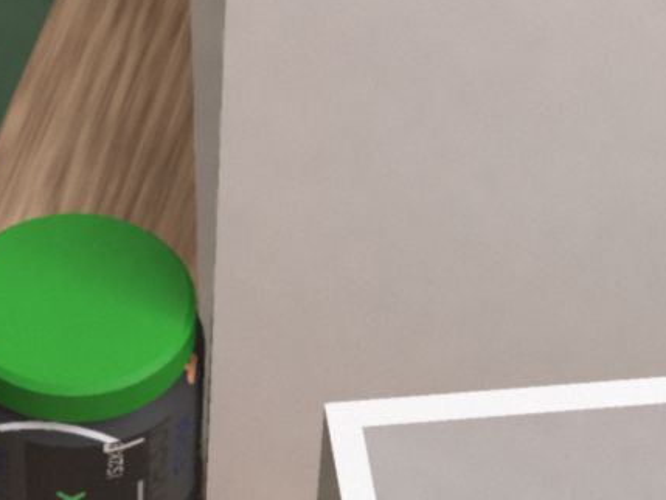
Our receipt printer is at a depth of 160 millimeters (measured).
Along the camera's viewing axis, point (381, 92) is 787 millimeters out.
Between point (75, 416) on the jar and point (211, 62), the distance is 242 millimeters.
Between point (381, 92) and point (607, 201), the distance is 73 millimeters.
